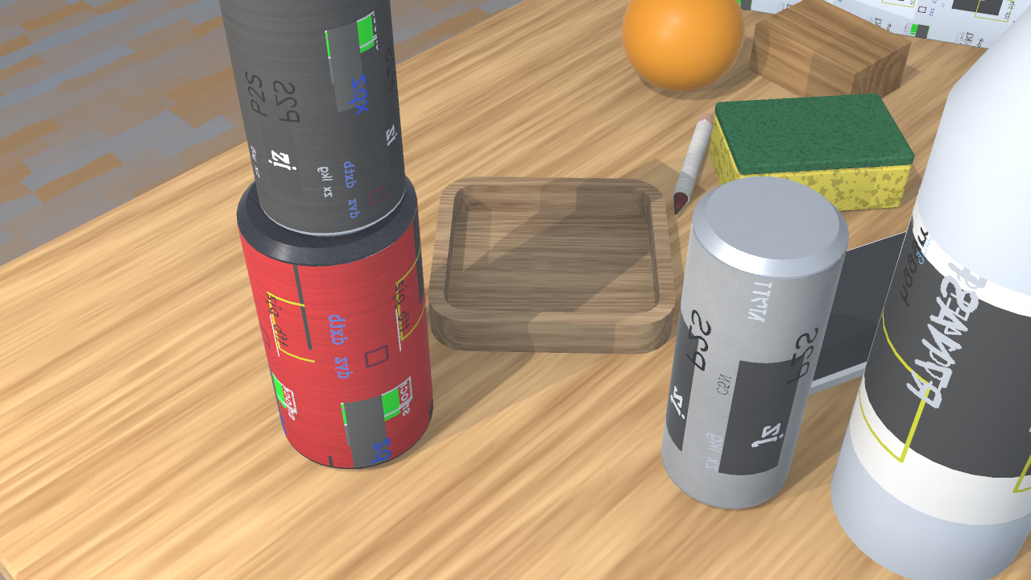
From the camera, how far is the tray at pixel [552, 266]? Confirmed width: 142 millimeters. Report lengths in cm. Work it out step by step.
Actual size ≈ 14.2 cm, as given
Edge pixels: (431, 262), (670, 267)
Apparent size = √((670 - 431)² + (267 - 262)²) = 239 px
Focal length ≈ 1130 px
Depth = focal length · actual size / apparent size = 1130 · 14.2 / 239 = 67.1 cm
